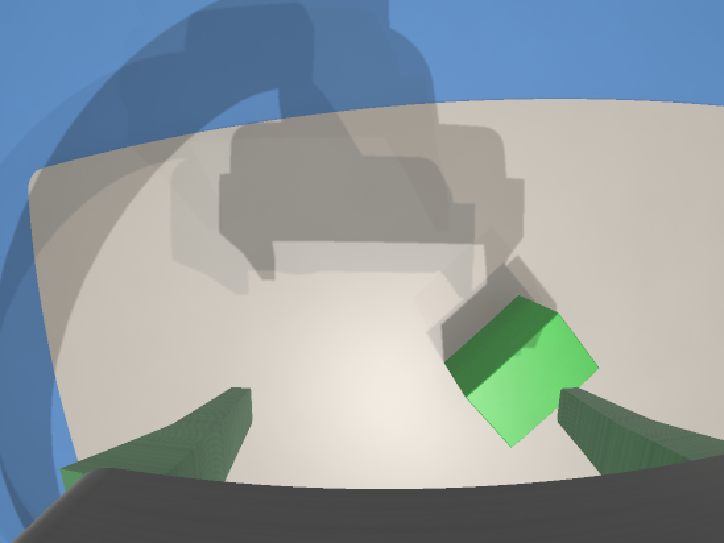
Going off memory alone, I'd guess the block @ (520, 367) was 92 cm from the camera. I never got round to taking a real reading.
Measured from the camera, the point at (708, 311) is 23 cm away.
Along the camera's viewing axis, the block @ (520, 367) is 18 cm out.
